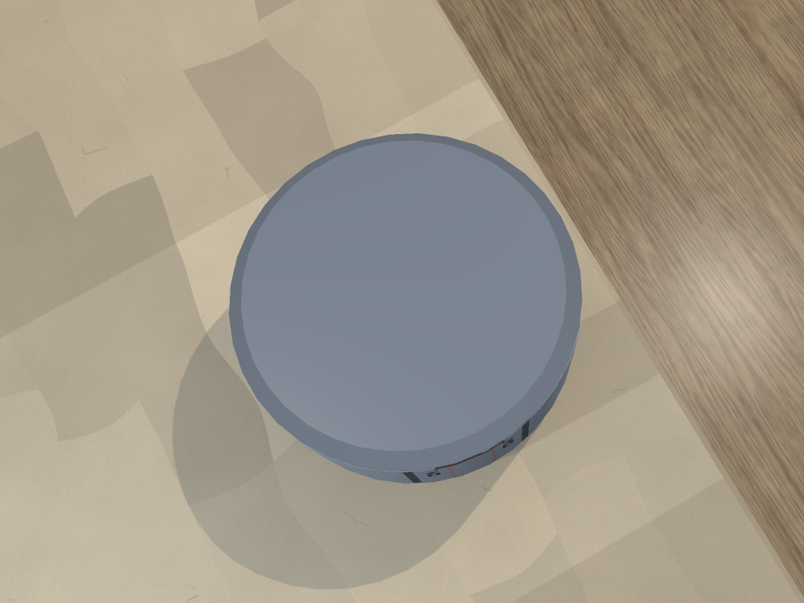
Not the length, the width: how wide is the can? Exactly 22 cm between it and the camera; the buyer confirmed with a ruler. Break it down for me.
Depth = 22.0 cm (as stated)
Opposite edges: (251, 226), (563, 383)
Span in pixels = √((563 − 251)² + (383 − 226)²) = 349 px
Focal length ≈ 930 px
Real span = depth × span in pixels / focal length = 22.0 × 349 / 930 = 8.3 cm
